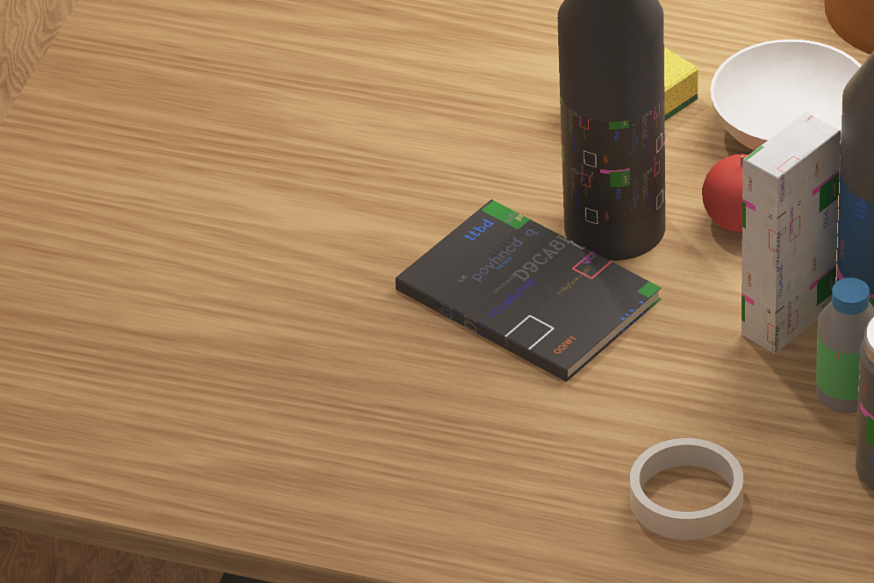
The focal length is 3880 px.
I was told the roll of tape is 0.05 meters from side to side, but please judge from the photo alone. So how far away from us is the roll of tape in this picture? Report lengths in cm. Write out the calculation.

Real span ≈ 9.0 cm
Edge pixels: (630, 489), (742, 489)
Span in pixels = 742 - 630 = 112 px
Distance from the camera = focal length · real span / span in pixels = 3880 · 9.0 / 112 = 311.8 cm
